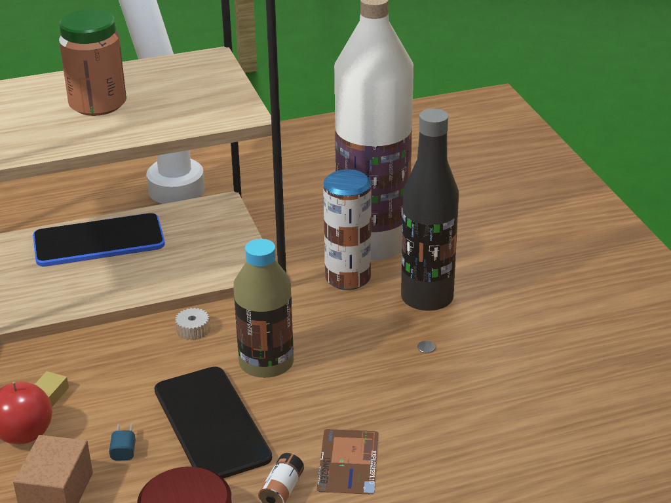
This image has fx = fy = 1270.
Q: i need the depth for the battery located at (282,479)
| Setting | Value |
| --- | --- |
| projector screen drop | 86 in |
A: Around 46 in
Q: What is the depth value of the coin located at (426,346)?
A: Around 54 in
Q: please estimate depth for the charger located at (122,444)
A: Around 48 in
